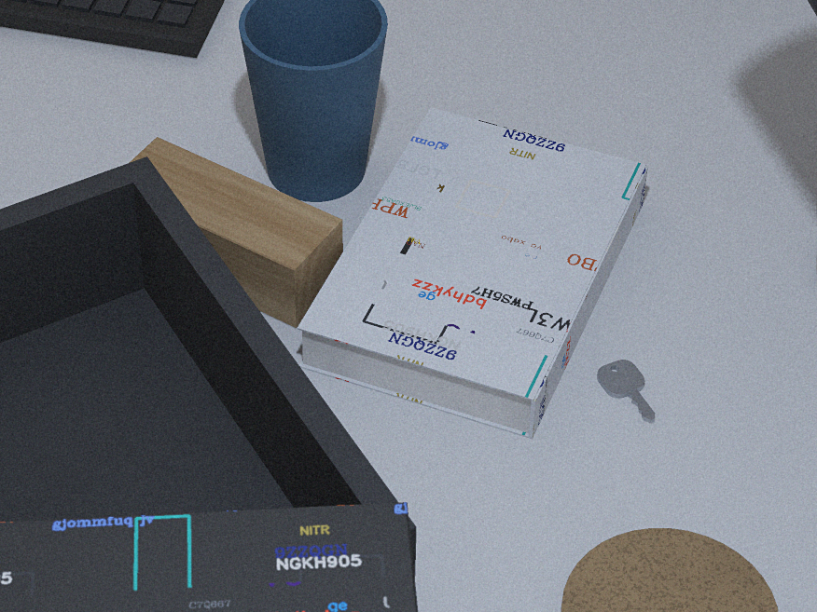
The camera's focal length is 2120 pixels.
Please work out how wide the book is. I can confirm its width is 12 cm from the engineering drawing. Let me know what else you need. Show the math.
Physical size ≈ 12.0 cm (as stated)
No estimate is needed, so the answer is 12.0 cm.
